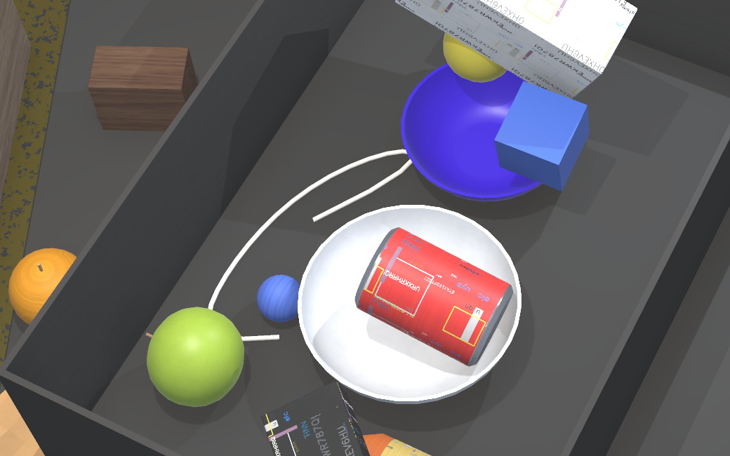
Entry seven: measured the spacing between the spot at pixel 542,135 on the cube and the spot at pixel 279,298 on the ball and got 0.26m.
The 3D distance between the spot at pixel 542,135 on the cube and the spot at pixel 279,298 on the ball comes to 0.26m.
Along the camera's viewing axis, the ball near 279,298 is 1.42m out.
